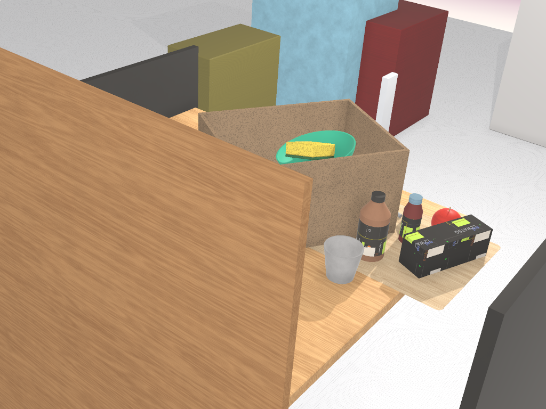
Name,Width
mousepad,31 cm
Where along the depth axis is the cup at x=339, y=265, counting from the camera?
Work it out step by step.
Physical size ≈ 10.4 cm
Edge pixels: (343, 235), (343, 283)
Apparent size = 283 - 235 = 48 px
Focal length ≈ 690 px
Distance = focal length · physical size / apparent size = 690 · 10.4 / 48 = 149.5 cm
